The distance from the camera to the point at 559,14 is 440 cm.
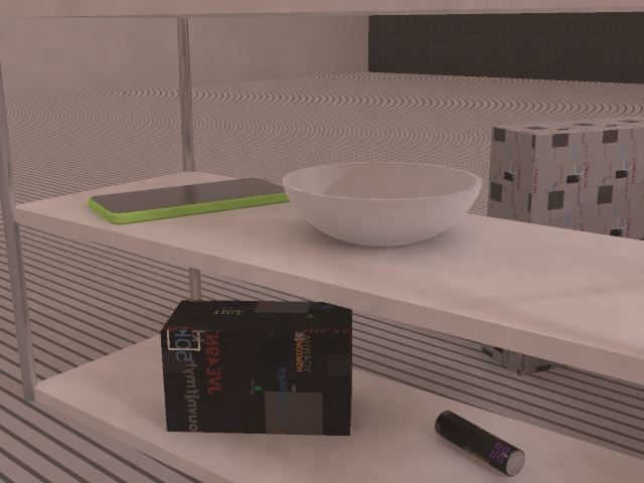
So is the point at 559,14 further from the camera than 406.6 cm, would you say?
yes
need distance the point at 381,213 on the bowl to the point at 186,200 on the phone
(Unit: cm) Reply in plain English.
I get 20.6 cm.
